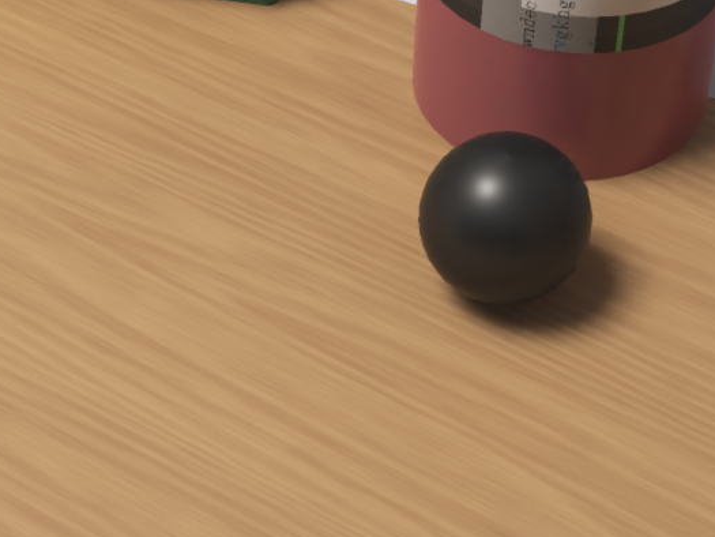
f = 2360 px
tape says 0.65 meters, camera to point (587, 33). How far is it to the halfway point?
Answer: 0.325 meters
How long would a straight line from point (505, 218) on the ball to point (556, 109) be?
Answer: 0.064 meters
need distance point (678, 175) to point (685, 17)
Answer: 0.054 meters
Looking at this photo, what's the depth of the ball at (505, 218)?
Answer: 0.617 meters
